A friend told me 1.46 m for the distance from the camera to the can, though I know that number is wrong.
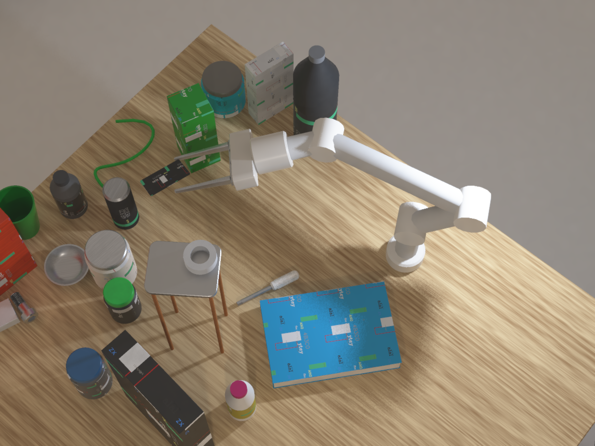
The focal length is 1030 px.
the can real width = 0.05 m
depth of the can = 1.97 m
